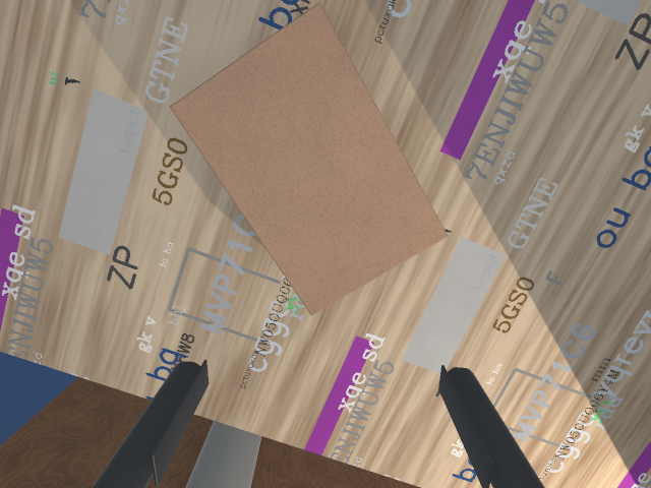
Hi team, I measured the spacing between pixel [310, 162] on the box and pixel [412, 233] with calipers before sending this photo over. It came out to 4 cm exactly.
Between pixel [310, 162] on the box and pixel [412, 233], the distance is 4 cm.
